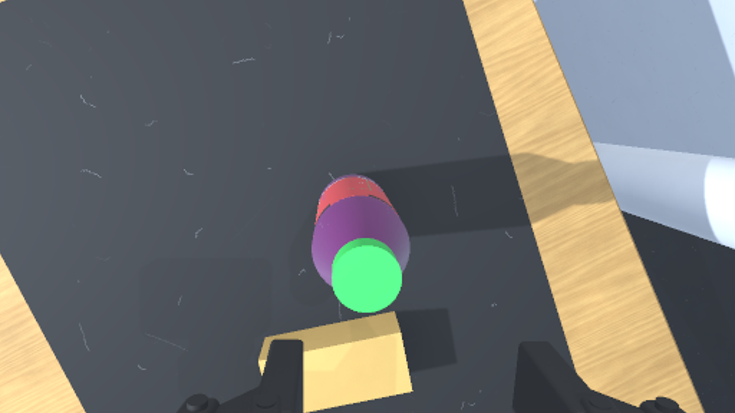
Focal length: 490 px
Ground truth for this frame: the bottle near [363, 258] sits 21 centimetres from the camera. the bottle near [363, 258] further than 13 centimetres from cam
yes
